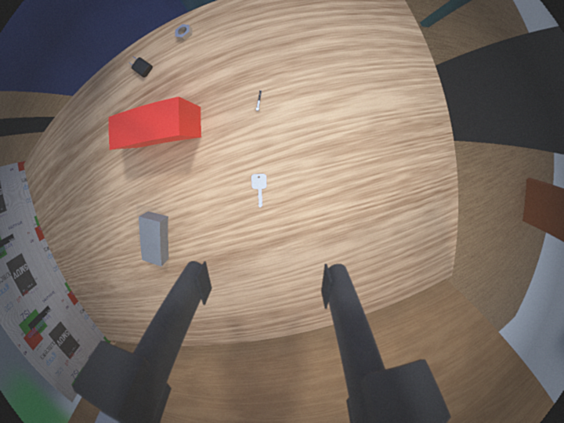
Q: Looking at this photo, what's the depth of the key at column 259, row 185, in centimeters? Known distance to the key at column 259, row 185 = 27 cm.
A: 27
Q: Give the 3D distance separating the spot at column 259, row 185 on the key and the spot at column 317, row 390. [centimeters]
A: 34.8
